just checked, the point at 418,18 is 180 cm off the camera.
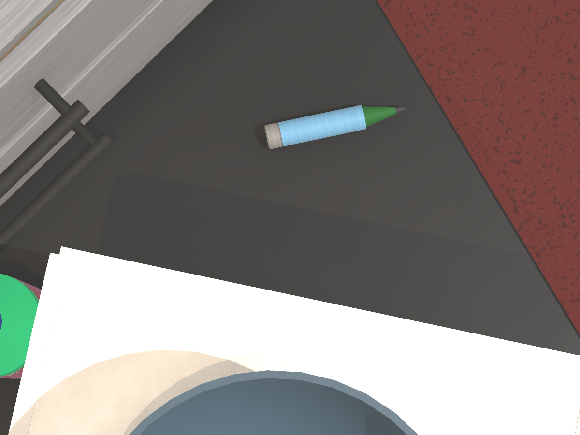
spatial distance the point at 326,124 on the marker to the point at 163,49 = 13.6 cm.
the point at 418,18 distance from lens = 180 cm.
